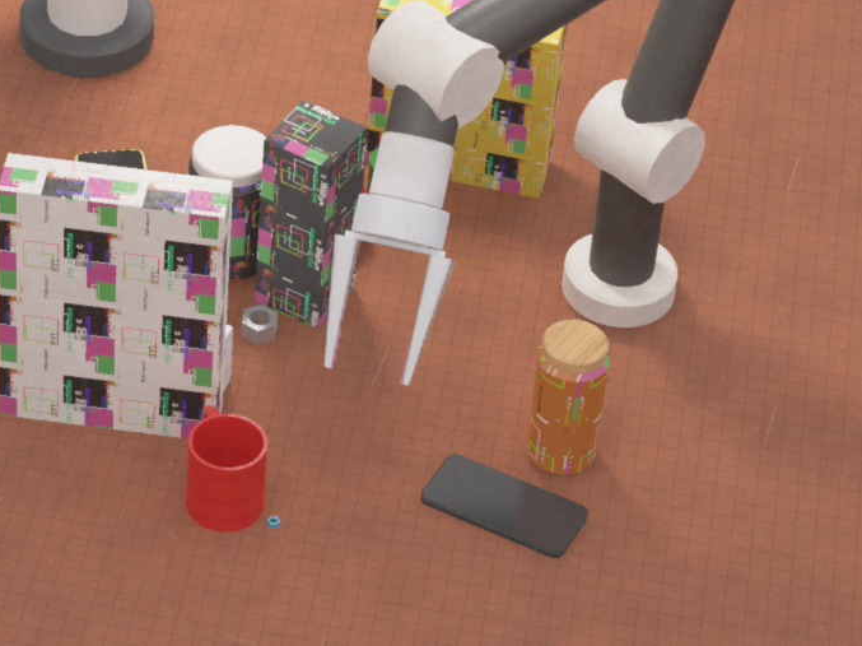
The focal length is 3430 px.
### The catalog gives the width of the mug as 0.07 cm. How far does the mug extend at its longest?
0.1 m

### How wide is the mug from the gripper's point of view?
Roughly 0.07 m. The 0.07 cm figure must have the wrong number or unit.

